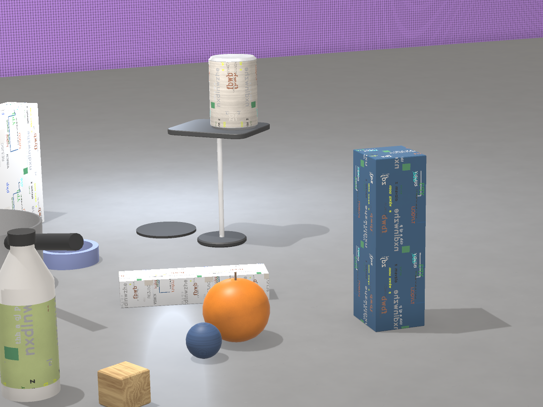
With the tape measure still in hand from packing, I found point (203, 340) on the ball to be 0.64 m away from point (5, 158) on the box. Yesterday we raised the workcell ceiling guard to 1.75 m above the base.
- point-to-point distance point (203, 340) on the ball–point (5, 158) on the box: 0.64 m
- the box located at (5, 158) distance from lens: 1.86 m
